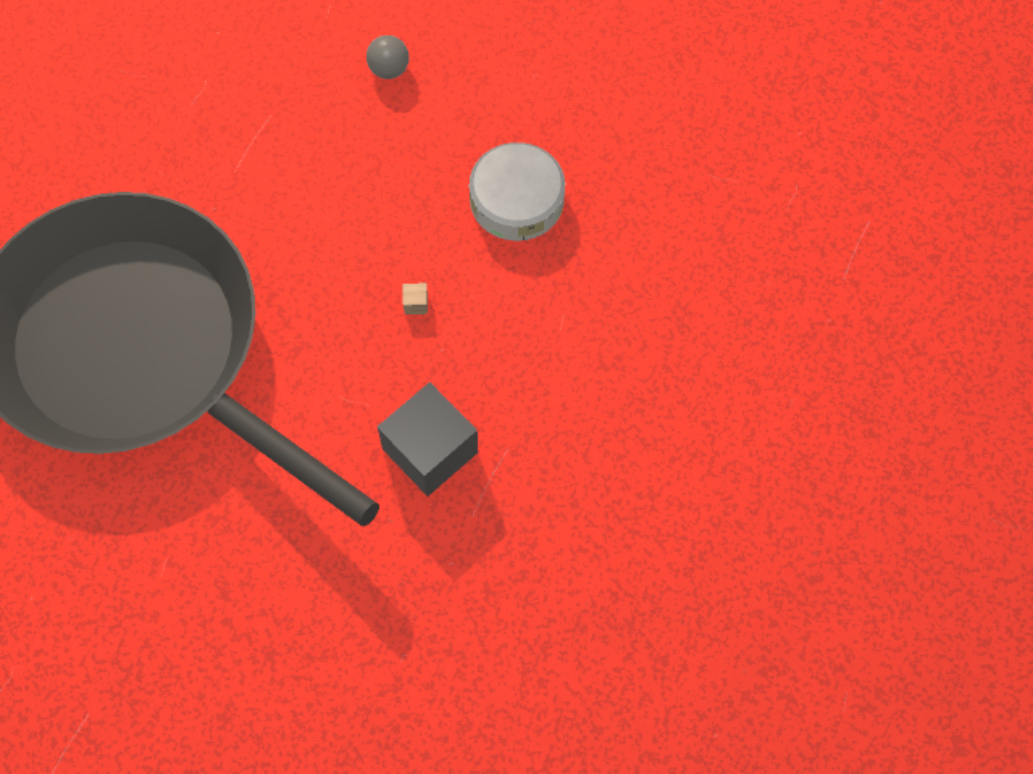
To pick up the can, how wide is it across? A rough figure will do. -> I'd put it at 8 centimetres.
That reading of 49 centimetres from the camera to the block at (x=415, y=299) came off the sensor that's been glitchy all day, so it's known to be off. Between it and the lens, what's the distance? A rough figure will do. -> About 120 centimetres.
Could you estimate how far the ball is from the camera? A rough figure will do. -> Looks like 127 centimetres.
